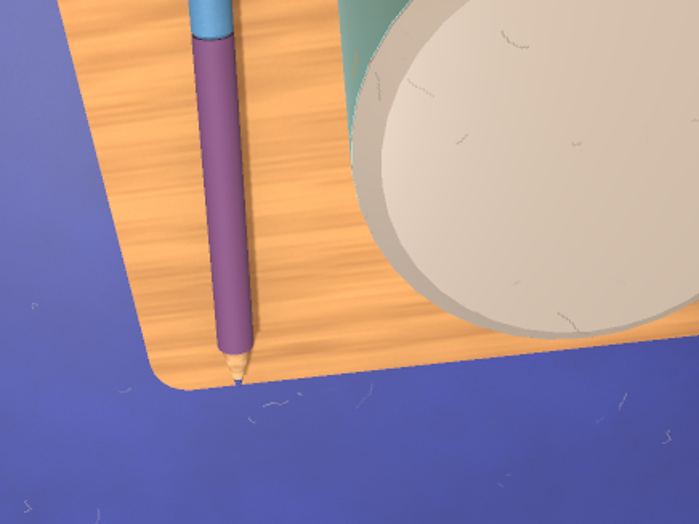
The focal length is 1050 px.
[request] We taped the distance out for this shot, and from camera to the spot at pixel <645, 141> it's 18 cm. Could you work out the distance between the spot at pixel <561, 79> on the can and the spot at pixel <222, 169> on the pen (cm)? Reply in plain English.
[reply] 17.4 cm
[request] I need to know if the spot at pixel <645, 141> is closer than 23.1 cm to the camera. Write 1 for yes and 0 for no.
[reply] 1
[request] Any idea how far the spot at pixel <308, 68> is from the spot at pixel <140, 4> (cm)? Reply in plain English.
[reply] Straight line: 5.6 cm.
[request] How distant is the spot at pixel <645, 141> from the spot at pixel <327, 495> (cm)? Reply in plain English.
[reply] It comes to 27.5 cm.
